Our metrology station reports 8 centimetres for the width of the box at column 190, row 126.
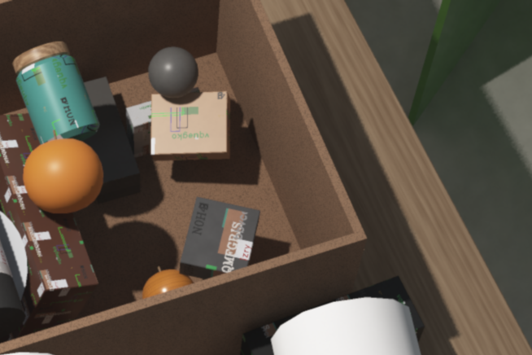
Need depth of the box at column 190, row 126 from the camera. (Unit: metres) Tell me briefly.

Depth: 1.57 metres.

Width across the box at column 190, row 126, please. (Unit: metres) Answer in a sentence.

No need to estimate: it's 0.08 metres.

